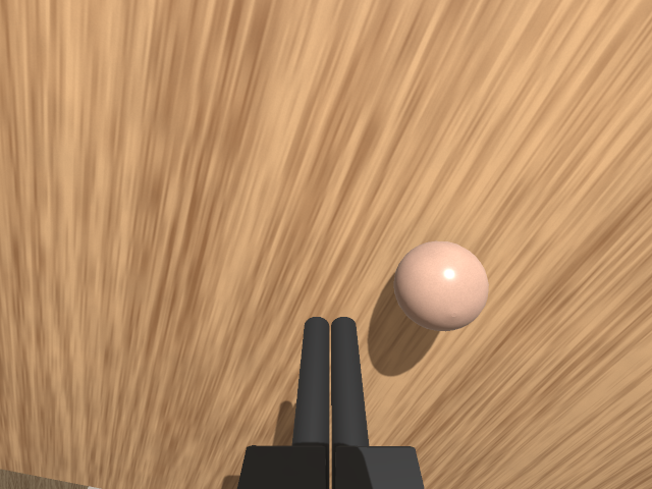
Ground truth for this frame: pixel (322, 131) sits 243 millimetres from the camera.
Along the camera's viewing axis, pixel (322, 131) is 243 millimetres out.
